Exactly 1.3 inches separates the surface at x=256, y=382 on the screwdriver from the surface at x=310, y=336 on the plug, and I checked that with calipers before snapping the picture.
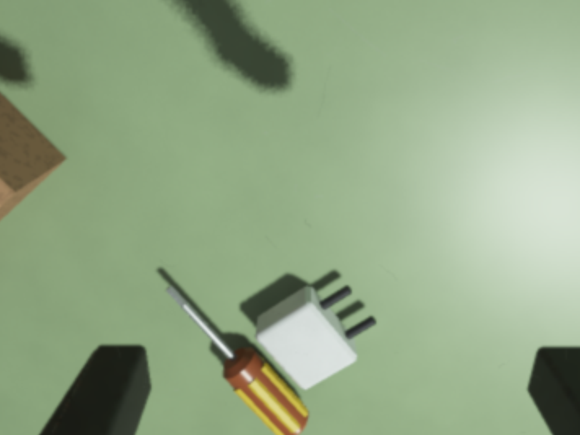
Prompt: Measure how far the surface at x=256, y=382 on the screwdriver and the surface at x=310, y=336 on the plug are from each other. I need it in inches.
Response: 1.3 inches

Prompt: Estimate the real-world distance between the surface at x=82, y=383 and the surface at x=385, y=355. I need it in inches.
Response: ~6.9 inches

